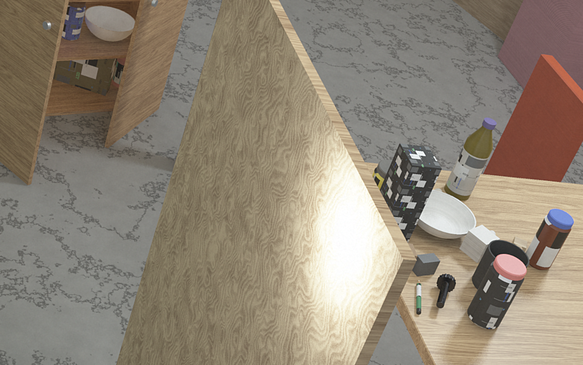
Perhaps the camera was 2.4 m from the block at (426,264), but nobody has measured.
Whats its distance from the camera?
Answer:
2.18 m
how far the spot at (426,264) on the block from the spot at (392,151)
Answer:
2.06 m
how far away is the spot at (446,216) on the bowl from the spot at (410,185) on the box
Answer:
0.26 m
